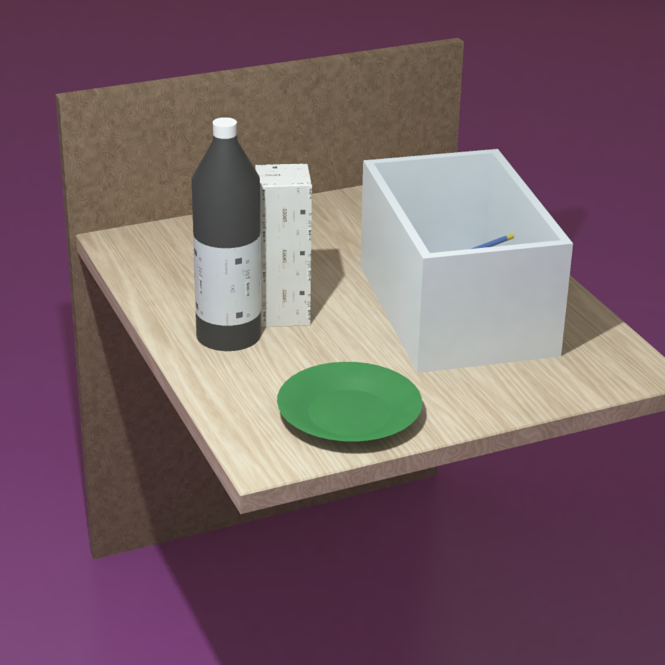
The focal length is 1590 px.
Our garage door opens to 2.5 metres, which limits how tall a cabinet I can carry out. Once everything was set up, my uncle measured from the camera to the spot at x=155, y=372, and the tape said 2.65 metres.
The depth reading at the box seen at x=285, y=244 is 2.65 metres.
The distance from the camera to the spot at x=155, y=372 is 2.65 metres.
